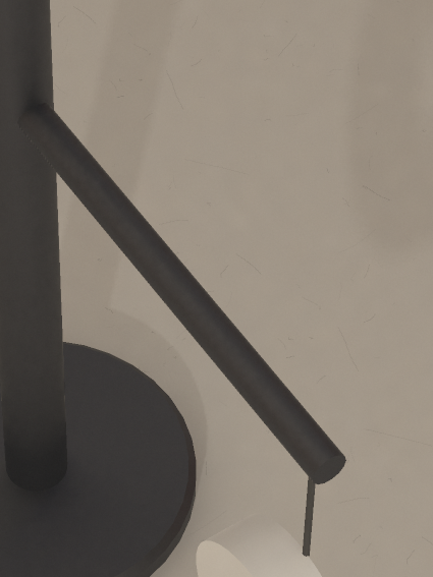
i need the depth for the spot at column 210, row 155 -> 128 cm
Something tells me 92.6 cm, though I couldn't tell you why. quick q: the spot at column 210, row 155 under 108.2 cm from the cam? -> Nope
